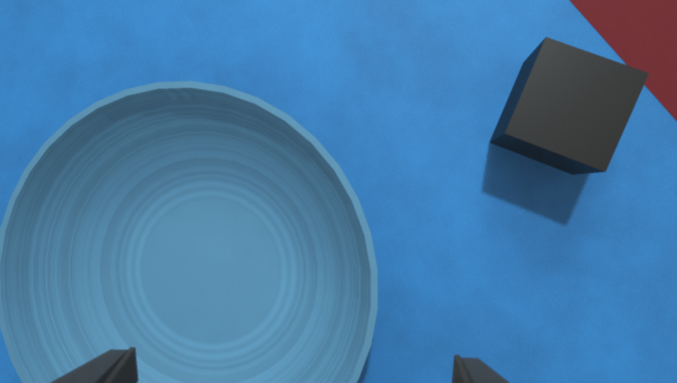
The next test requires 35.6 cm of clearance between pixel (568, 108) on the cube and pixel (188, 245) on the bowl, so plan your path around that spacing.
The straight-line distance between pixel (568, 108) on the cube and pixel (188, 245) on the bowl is 19.7 cm.
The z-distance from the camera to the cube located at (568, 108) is 20.6 cm.
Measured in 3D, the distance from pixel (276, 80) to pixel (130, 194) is 9.9 cm.
